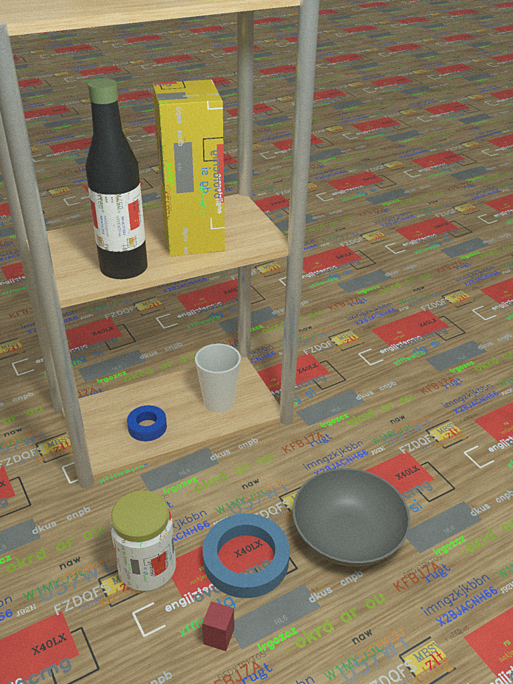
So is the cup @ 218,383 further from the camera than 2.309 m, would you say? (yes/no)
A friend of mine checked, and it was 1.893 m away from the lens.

no

